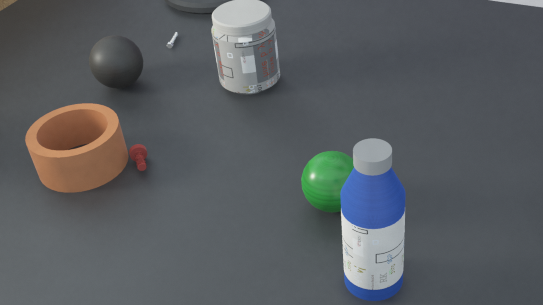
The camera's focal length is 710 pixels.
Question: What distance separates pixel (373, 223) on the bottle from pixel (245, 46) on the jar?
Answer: roughly 14.1 inches

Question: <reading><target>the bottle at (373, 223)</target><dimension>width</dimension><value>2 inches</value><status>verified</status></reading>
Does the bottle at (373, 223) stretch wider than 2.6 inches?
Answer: no

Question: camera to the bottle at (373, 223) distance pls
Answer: roughly 22.1 inches

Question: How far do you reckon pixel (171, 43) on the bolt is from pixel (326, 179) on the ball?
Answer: roughly 16.7 inches

